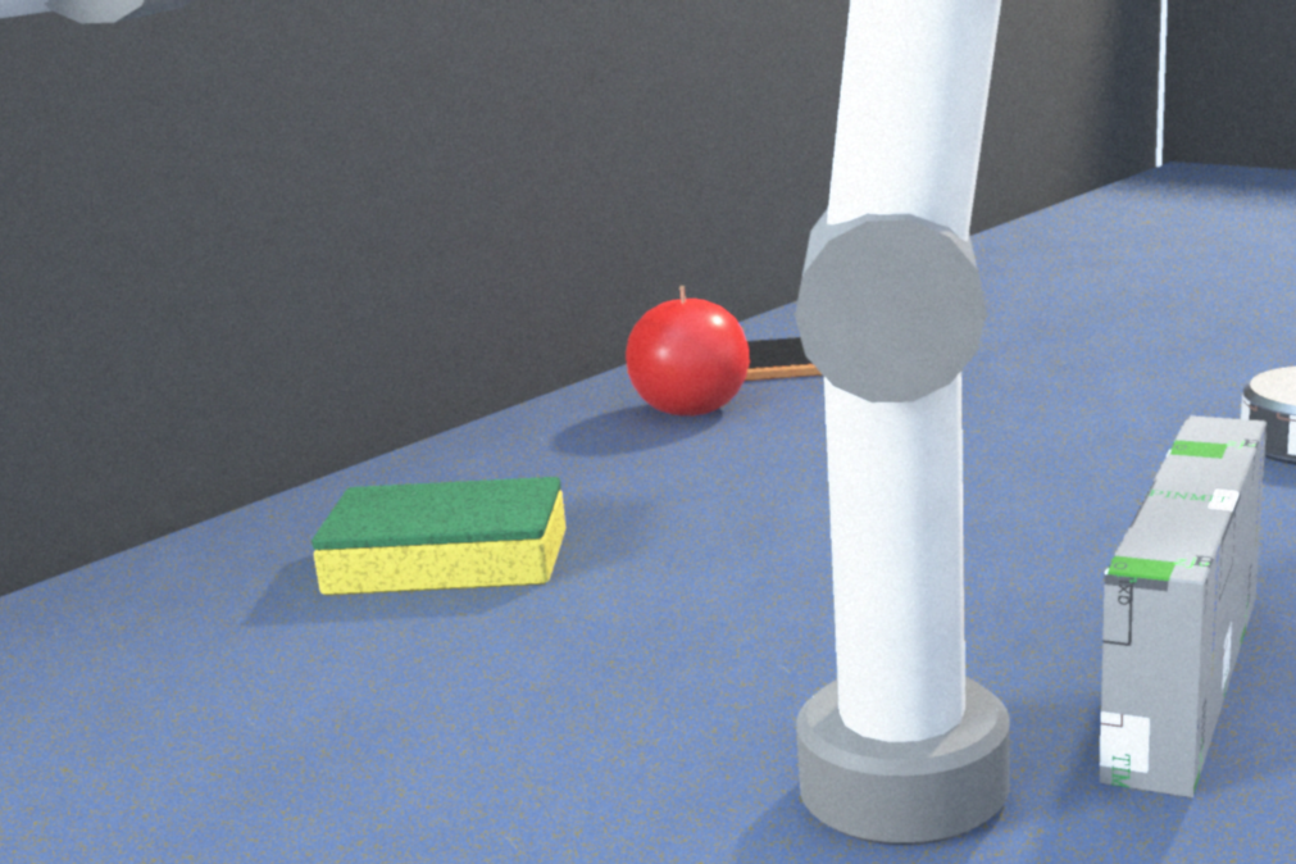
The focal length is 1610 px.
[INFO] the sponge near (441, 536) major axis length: 12 cm
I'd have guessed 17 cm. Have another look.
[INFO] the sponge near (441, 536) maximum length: 12 cm
